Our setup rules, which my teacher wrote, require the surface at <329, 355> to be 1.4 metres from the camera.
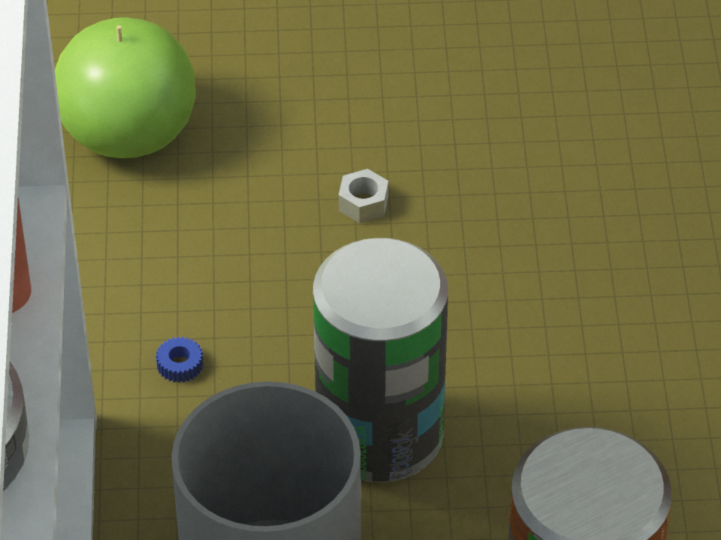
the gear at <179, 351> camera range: 1.455 metres.
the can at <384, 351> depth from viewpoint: 1.318 metres.
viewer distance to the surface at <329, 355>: 1.339 metres.
